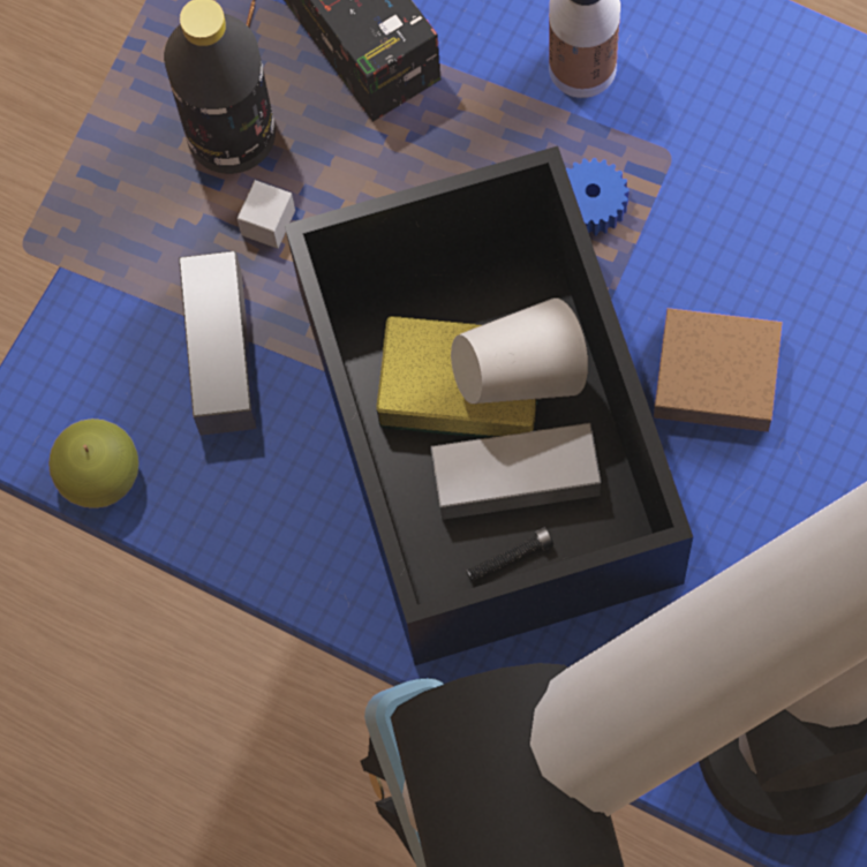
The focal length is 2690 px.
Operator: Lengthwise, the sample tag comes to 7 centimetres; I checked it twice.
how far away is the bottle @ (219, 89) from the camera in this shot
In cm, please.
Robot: 189
